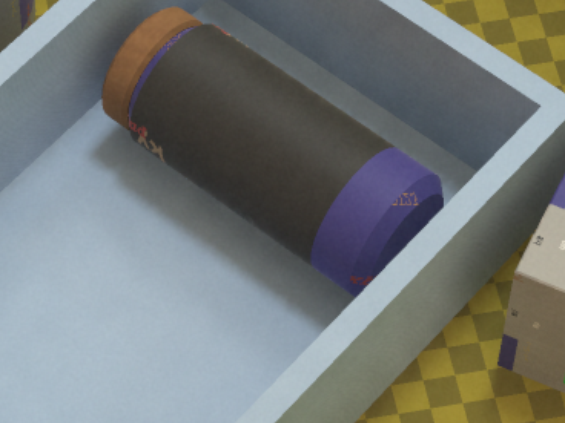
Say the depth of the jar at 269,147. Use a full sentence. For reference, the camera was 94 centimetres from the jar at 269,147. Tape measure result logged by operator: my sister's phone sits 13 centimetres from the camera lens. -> Seen from the camera, the jar at 269,147 lies at a depth of 94 centimetres.
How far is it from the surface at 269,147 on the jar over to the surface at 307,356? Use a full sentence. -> The Euclidean distance from the surface at 269,147 on the jar to the surface at 307,356 measures 9.3 centimetres.
